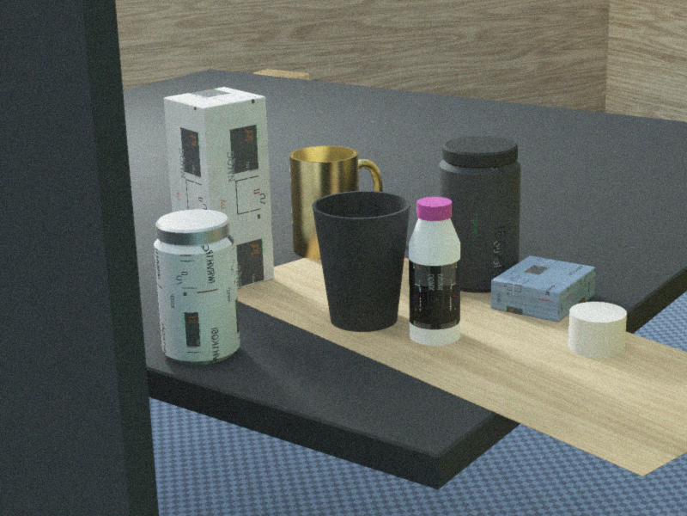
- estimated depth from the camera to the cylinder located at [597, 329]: 104.9 centimeters
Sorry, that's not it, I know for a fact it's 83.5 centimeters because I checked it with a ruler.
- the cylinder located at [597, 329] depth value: 83.5 centimeters
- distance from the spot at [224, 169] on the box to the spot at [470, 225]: 19.4 centimeters
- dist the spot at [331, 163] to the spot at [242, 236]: 10.4 centimeters
